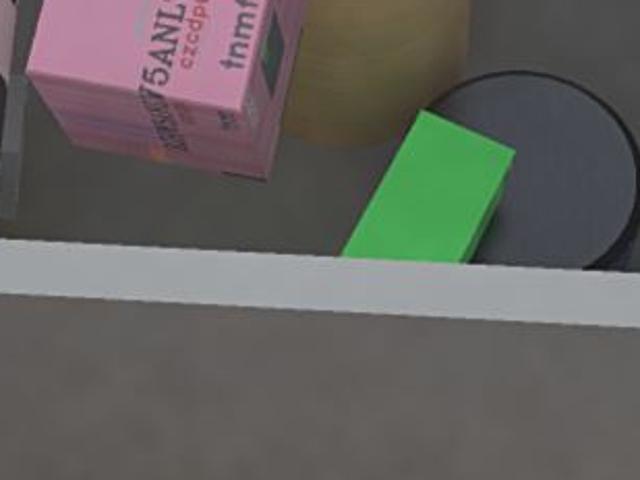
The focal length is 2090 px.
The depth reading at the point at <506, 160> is 0.67 meters.
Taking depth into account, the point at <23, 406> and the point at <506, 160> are 0.19 meters apart.
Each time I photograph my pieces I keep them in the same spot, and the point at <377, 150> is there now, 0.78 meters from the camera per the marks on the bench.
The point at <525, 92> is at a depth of 0.75 meters.
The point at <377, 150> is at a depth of 0.78 meters.
